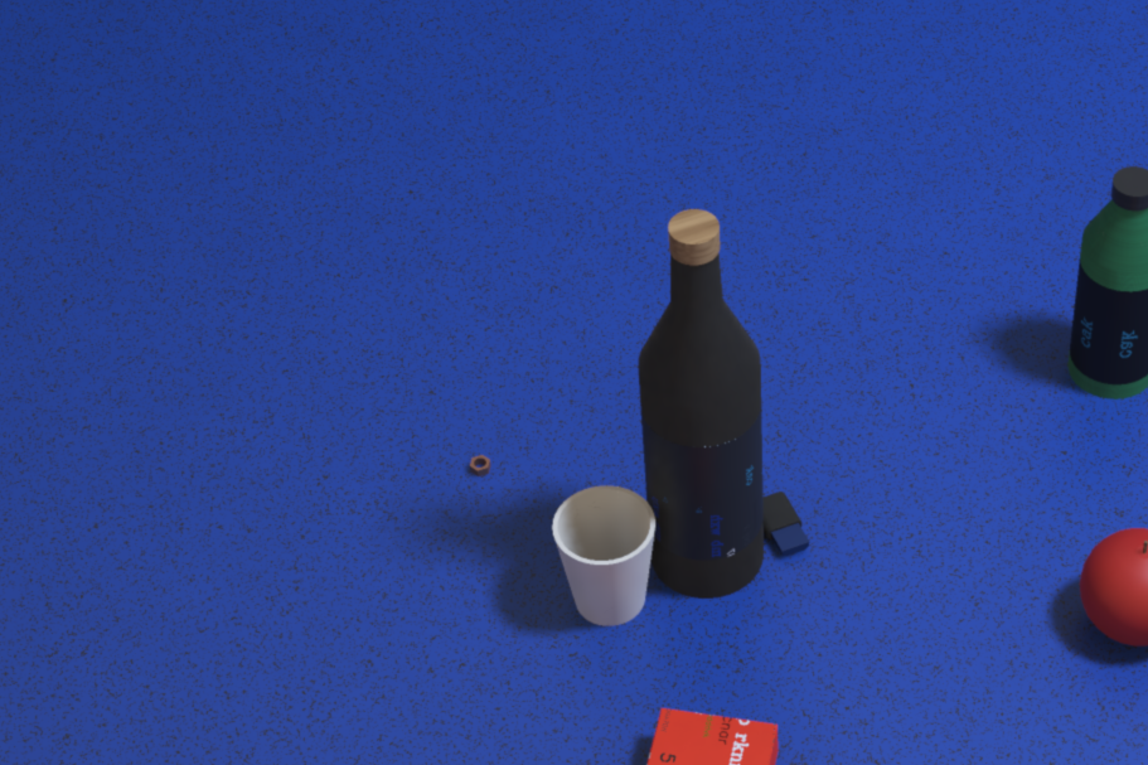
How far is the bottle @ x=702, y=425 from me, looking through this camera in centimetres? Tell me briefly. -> Roughly 151 cm from the viewpoint.
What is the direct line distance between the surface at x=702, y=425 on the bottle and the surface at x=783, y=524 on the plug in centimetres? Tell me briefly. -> approx 17 cm
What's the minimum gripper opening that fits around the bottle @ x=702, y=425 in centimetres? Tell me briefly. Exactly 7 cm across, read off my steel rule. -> 7 cm
